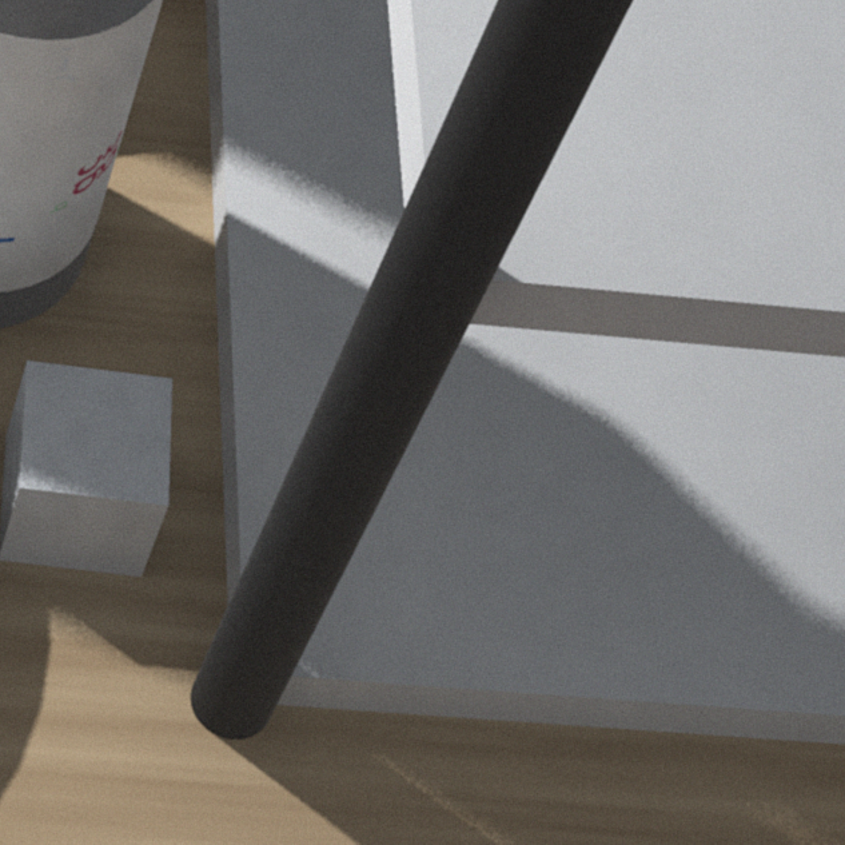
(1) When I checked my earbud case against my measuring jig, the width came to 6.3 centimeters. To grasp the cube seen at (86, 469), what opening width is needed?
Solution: 3.4 centimeters.
